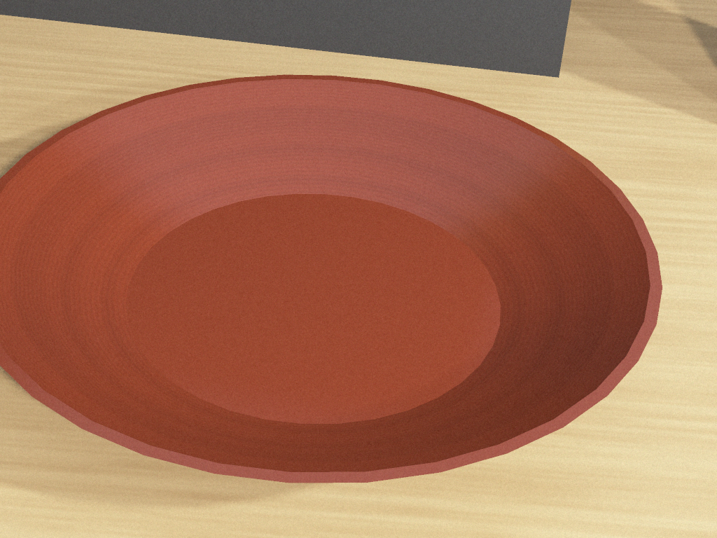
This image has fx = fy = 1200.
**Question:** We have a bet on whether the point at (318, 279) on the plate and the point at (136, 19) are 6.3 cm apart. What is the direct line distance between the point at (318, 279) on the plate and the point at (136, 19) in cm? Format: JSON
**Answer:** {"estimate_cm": 17.5}

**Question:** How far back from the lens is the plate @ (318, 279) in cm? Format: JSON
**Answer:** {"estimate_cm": 32.9}

